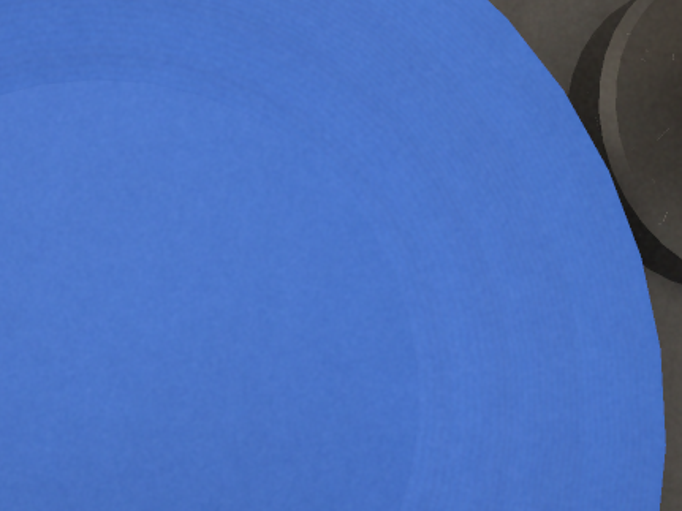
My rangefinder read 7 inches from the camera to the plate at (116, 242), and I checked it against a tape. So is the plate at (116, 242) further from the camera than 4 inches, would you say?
yes
